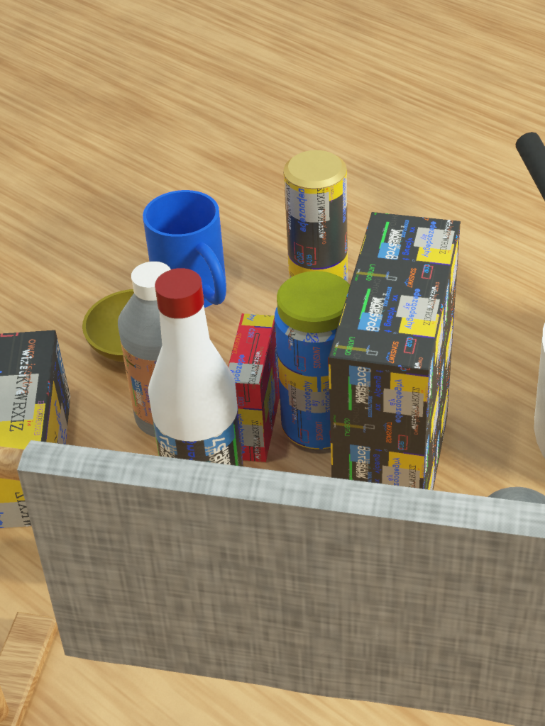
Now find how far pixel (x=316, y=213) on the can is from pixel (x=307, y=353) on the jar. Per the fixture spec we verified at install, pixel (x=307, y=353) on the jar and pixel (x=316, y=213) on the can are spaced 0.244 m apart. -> 0.244 m
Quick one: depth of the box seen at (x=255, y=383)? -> 1.296 m
